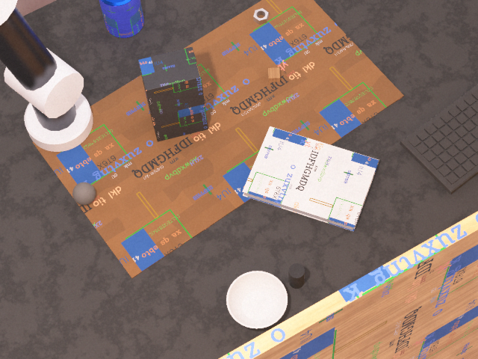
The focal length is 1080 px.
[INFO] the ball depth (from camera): 1.86 m
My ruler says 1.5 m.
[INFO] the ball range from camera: 1.5 m
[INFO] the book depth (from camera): 1.52 m
